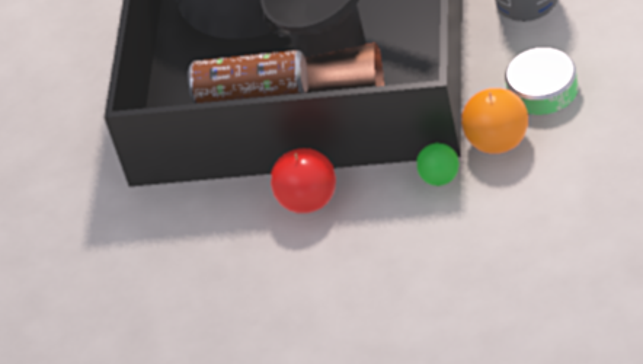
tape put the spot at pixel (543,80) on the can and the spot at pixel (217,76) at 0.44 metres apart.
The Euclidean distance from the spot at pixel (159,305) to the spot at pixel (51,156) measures 0.34 metres.
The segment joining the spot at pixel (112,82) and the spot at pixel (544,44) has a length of 0.6 metres.
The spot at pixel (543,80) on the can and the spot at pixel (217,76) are 0.44 metres apart.
